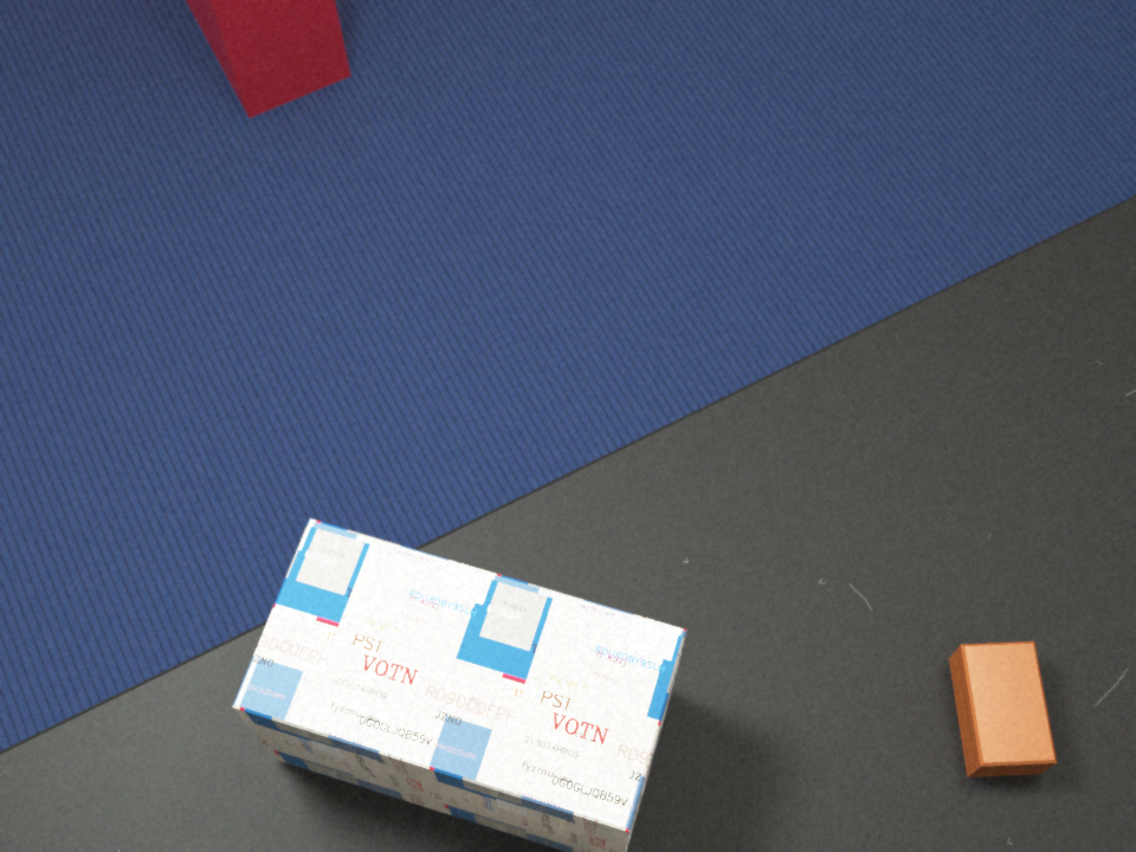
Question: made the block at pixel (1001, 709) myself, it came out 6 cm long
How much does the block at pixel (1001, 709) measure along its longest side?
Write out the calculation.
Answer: Physical span ~ 6.0 cm, as given
No estimate is needed, so the answer is 6.0 cm.
